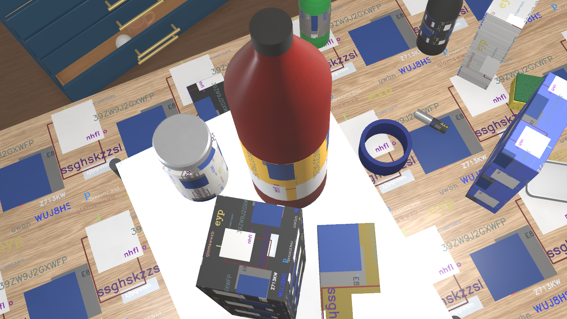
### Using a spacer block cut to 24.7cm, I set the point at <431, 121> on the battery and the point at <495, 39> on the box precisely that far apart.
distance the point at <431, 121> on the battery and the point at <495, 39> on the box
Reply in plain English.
Straight line: 24.7cm.

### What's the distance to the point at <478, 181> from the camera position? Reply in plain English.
The depth is 128.4cm.

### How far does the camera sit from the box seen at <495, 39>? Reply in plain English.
Depth: 130.5cm.

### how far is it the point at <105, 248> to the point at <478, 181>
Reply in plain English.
It comes to 87.7cm.

